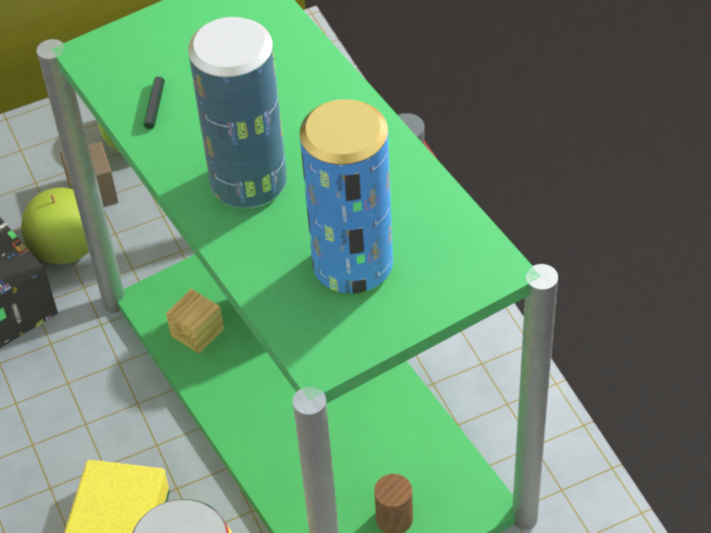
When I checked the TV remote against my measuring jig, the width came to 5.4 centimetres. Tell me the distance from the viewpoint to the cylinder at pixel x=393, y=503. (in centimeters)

129.3

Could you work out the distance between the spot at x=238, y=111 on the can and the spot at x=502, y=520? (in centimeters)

43.9

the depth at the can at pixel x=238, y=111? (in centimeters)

107.1

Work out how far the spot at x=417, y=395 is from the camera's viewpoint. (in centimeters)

140.7

